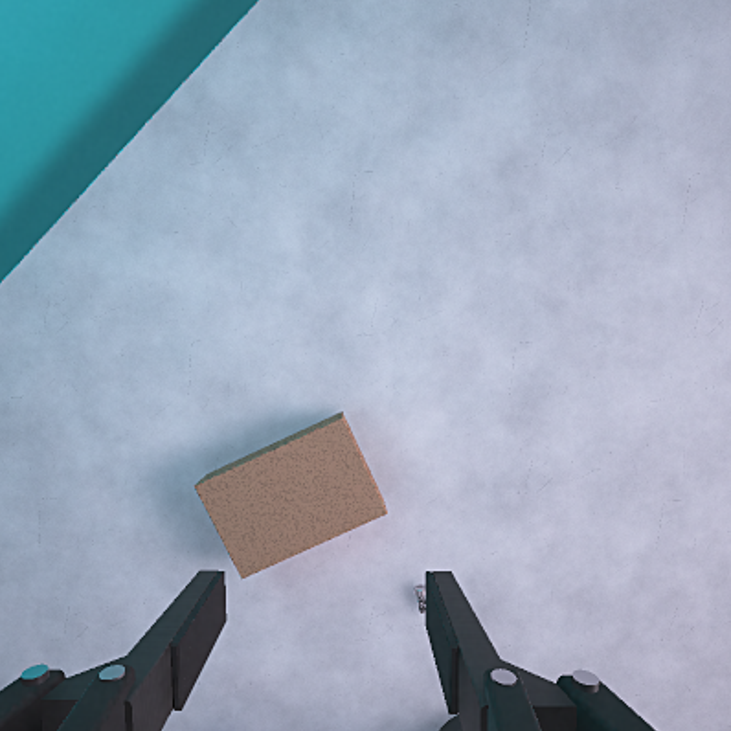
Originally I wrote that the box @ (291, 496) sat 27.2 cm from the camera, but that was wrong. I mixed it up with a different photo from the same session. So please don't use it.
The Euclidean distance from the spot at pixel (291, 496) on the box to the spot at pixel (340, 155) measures 27.3 cm.
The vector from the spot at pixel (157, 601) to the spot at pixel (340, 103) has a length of 44.3 cm.
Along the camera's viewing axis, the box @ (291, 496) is 36.8 cm out.
